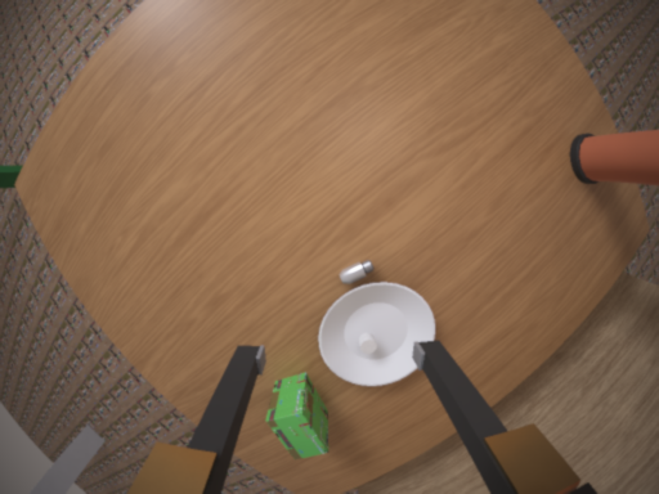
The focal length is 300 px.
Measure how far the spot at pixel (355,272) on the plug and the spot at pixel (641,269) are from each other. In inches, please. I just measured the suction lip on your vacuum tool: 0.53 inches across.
103

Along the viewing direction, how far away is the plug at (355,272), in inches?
15.3

